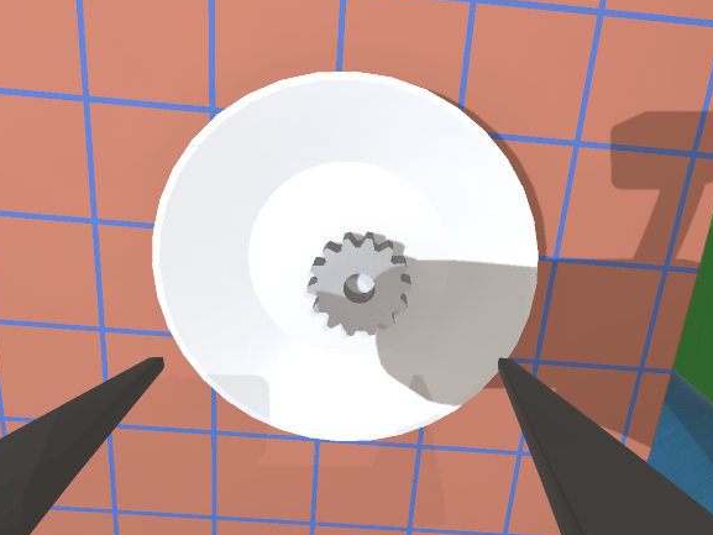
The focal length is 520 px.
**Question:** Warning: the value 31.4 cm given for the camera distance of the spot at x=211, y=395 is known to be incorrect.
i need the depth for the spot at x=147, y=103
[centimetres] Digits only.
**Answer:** 23.4

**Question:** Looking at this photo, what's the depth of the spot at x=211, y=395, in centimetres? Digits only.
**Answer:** 27.4

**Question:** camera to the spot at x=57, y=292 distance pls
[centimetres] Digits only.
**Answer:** 26.2

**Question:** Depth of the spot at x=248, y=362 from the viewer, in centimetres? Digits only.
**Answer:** 25.2

